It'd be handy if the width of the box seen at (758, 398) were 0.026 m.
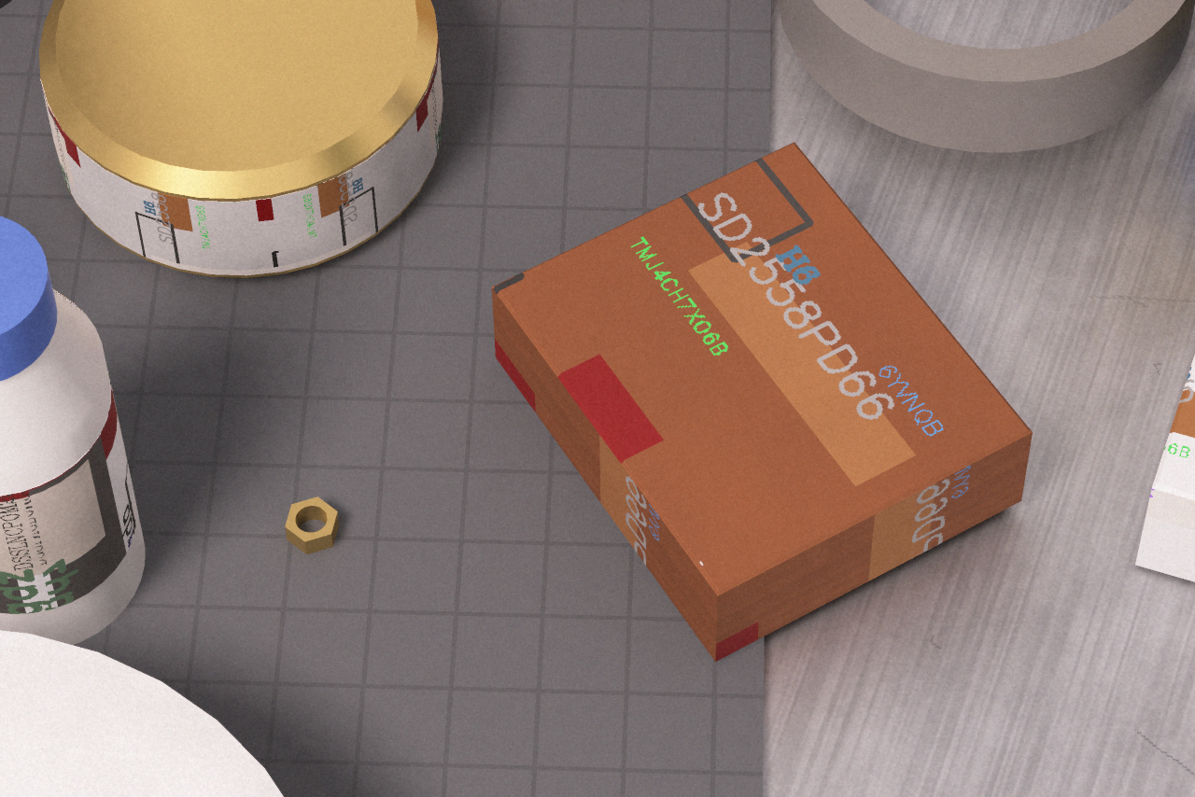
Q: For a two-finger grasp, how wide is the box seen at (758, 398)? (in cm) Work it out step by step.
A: Depth ≈ 71.0 cm
Edge pixels: (602, 505), (909, 283)
Span in the image = √((909 − 602)² + (505 − 283)²) = 379 px
Focal length ≈ 3500 px
Actual span = depth × span in the image ÷ focal length = 71.0 × 379 ÷ 3500 = 7.7 cm
